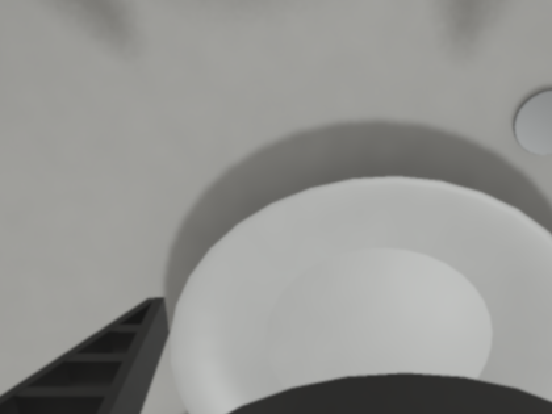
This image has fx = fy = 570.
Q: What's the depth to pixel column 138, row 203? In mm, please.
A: About 223mm
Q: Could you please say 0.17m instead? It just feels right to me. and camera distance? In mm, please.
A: About 223mm
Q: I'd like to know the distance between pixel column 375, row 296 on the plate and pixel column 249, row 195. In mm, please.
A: About 66mm
